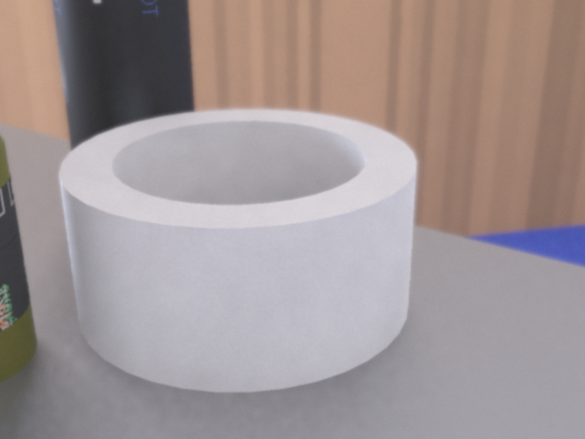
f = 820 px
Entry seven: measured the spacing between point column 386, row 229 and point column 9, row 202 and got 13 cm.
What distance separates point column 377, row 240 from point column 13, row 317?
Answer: 13 cm
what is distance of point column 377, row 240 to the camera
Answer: 28.2 cm
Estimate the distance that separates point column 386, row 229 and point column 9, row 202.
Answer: 13 cm
